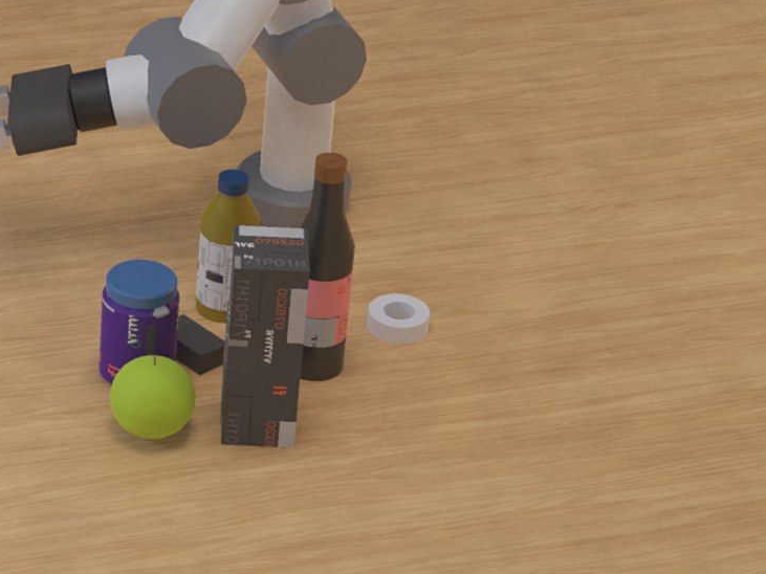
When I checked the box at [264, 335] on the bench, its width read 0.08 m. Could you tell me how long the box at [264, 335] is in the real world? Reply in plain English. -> 0.23 m end to end.
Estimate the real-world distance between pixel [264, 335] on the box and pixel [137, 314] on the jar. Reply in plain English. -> It comes to 0.16 m.
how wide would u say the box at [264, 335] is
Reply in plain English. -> That's given as 0.08 m.
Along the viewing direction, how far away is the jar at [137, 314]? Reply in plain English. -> That's 3.29 m.
